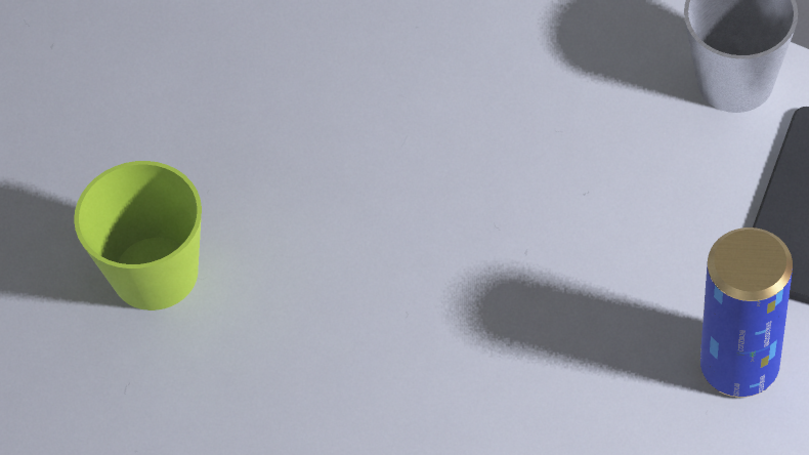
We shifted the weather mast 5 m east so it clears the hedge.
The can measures 0.05 m across.
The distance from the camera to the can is 1.61 m.
